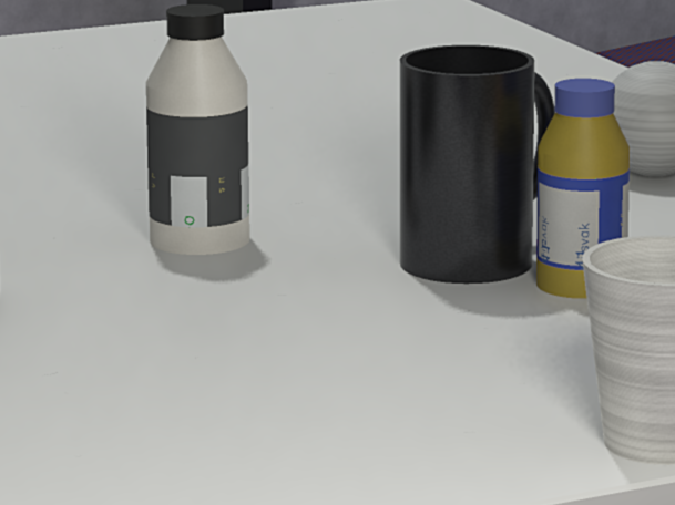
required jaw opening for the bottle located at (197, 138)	5.3 centimetres
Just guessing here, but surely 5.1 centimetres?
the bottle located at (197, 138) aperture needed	5.3 centimetres
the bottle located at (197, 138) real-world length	13.1 centimetres
